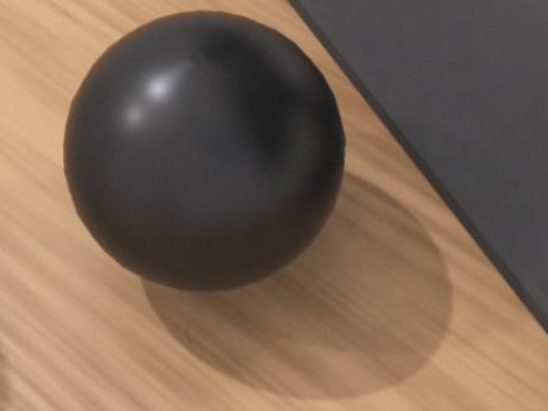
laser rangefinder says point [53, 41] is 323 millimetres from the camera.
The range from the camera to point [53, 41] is 323 millimetres.
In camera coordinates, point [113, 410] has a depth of 257 millimetres.
